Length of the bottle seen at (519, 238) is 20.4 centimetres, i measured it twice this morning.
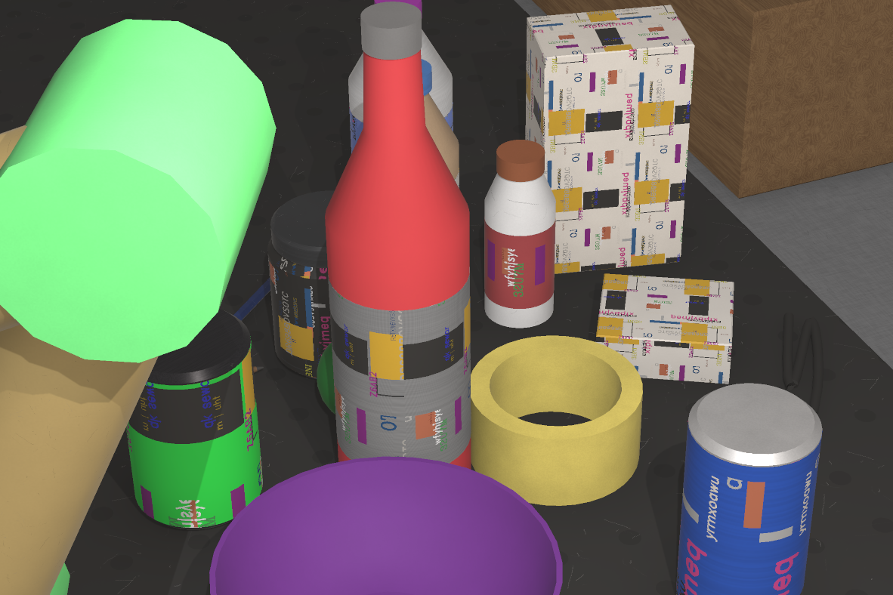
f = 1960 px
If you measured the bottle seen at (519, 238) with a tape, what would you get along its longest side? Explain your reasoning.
Physical span = 20.4 cm, as given
No estimate is needed, so the answer is 20.4 cm.
